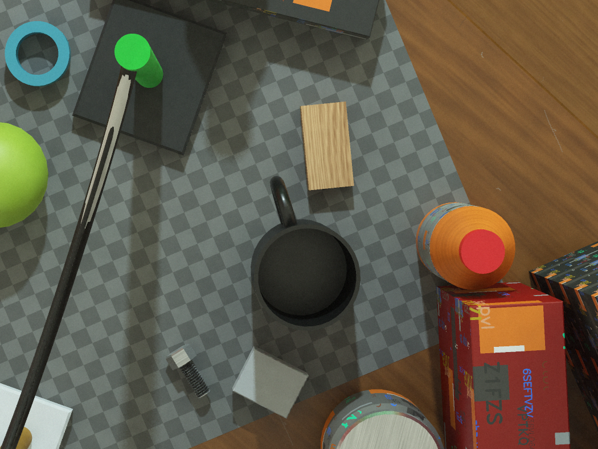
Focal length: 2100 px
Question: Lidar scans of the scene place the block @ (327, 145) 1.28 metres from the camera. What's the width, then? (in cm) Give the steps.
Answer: Depth = 128.0 cm, as given
Endpoints: (304, 148), (349, 143)
Apparent size = √((349 − 304)² + (148 − 143)²) = 45 px
Real size = depth × apparent size ÷ focal length = 128.0 × 45 ÷ 2100 = 2.7 cm
